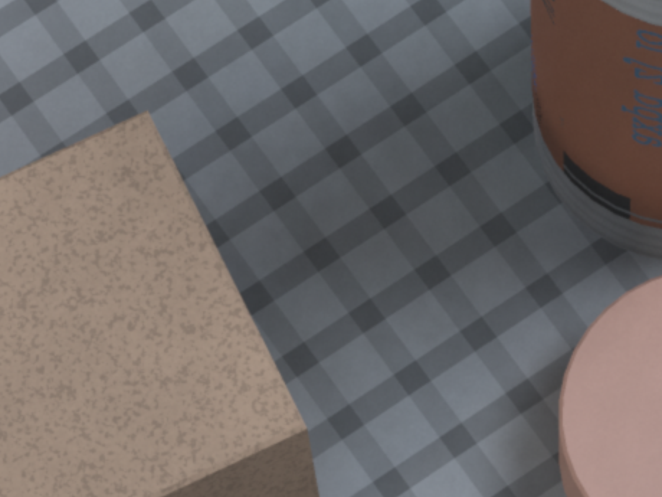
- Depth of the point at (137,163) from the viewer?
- 67.7 cm
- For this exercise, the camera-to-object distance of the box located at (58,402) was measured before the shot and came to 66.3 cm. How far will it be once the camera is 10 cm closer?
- 56.3 cm
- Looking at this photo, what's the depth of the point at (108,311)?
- 66.8 cm
